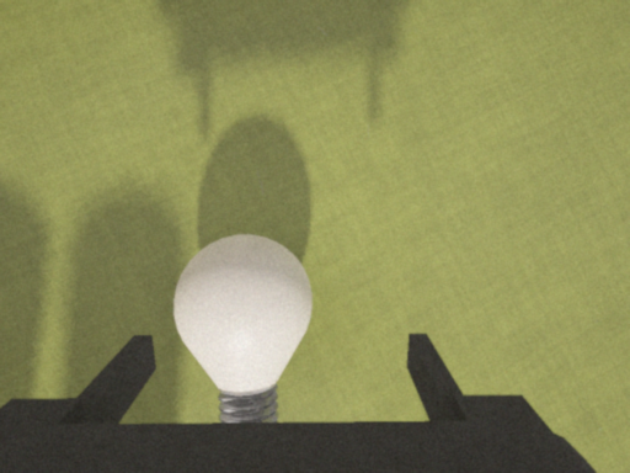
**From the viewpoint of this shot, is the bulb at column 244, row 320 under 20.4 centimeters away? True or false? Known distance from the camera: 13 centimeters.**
true

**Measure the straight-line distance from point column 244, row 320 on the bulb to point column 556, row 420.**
19 centimeters

